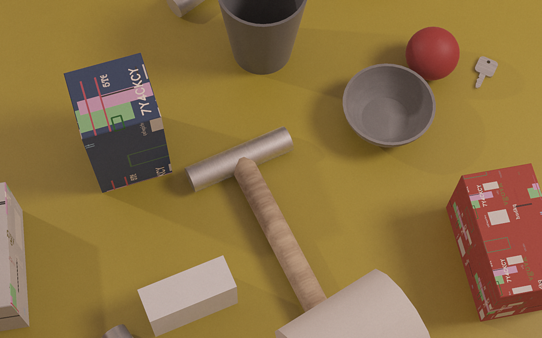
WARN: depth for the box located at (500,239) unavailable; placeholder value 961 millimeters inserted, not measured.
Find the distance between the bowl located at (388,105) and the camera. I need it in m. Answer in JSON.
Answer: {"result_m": 0.966}
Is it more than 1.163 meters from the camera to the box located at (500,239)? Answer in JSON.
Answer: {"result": false}
